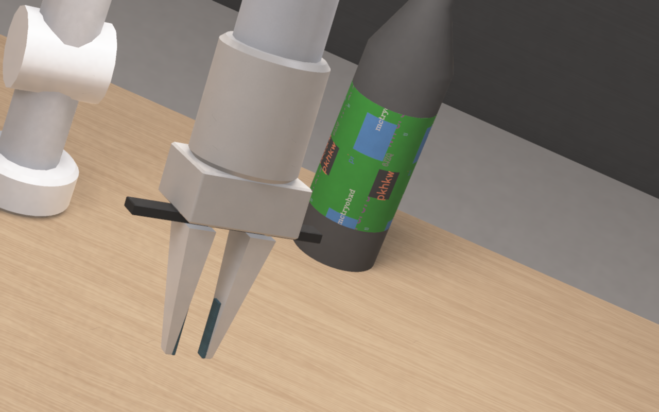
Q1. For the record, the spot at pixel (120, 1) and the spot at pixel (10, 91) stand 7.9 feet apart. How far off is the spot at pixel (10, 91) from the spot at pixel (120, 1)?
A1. Using the given value, 7.9 feet.

